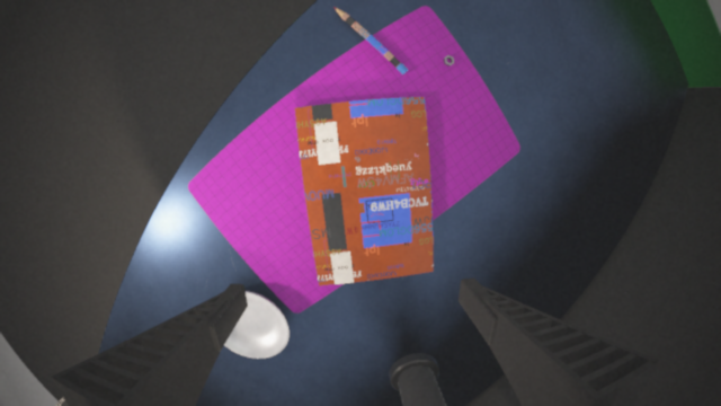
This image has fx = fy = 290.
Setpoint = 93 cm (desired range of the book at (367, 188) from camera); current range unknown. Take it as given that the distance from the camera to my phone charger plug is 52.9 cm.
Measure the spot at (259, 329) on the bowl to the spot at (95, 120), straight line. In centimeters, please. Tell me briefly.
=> Estimated: 149.7 cm.
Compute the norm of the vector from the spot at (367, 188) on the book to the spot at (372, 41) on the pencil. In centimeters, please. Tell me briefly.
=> My estimate is 19.2 cm.
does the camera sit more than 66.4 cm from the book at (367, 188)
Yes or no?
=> no
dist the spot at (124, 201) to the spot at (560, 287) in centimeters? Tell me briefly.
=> approx 171.6 cm
